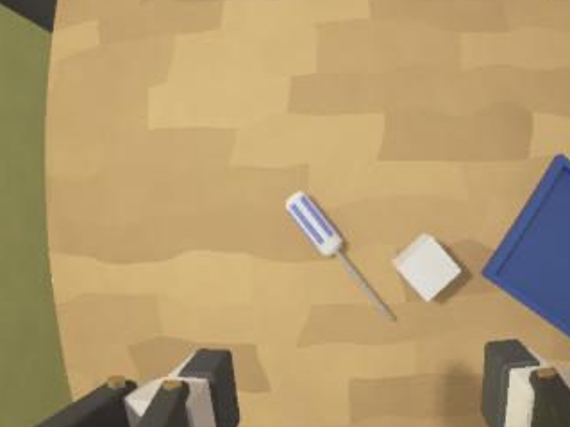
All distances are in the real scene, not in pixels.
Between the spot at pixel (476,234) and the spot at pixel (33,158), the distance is 694 mm.
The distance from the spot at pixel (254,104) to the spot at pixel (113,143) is 121 mm.
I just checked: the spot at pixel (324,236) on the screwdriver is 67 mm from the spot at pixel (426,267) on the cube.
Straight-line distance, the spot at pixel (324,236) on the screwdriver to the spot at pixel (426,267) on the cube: 67 mm.
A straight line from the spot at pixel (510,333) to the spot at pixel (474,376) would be 41 mm long.
